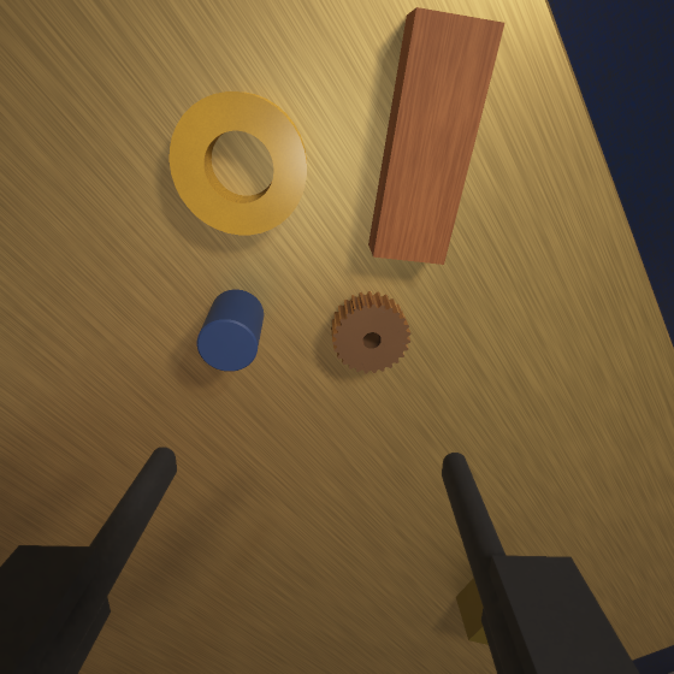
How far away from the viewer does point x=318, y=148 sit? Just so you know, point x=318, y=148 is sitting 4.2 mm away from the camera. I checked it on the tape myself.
That 4.2 mm doesn't fit this picture. I'd estimate 226 mm.
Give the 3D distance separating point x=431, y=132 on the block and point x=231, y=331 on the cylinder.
133 mm
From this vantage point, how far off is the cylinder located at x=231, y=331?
226 mm
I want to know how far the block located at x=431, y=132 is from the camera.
206 mm
